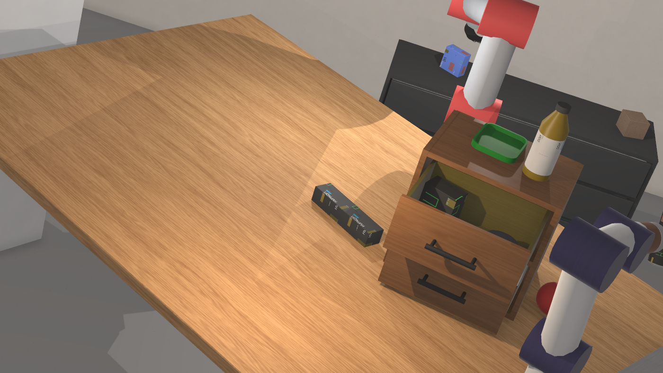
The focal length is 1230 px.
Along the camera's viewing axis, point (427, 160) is 2.62 m out.
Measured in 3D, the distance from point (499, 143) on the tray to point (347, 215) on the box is 0.38 m.
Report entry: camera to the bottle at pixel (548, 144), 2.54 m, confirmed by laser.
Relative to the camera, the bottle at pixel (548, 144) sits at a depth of 2.54 m.
